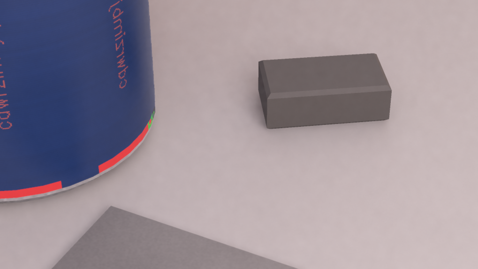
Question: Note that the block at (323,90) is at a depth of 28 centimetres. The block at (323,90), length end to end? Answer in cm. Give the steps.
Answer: Distance from the camera ~ 28.0 cm (given)
Opposite edges: (259, 95), (389, 85)
Apparent size = sqrt((389 - 259)**2 + (95 - 85)**2) = 130 px
Focal length ~ 970 px
Actual size = distance from the camera * apparent size / focal length = 28.0 * 130 / 970 = 3.8 cm
